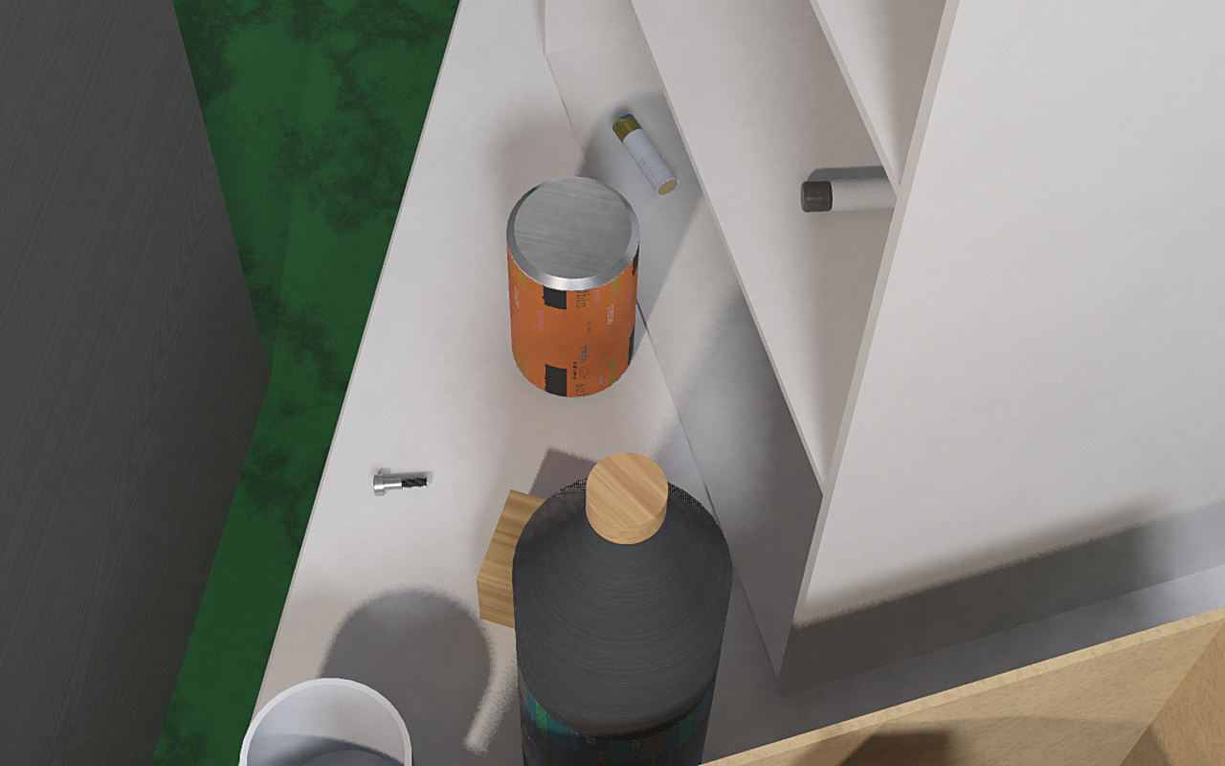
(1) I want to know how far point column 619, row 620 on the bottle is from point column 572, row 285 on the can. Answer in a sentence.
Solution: The distance from point column 619, row 620 on the bottle to point column 572, row 285 on the can is 26.7 centimeters.
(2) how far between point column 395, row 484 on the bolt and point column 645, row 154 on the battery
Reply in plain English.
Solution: Straight-line distance, point column 395, row 484 on the bolt to point column 645, row 154 on the battery: 23.8 centimeters.
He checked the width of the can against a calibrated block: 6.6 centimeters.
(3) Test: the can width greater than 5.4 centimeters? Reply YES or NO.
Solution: YES
